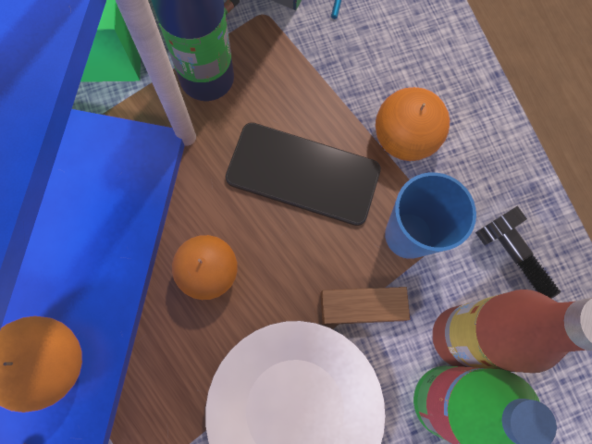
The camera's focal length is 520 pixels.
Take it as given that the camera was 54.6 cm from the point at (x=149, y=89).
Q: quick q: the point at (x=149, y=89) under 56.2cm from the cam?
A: yes
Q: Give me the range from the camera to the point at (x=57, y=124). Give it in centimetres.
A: around 26.4cm
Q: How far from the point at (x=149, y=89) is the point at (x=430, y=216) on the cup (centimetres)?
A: around 31.7cm
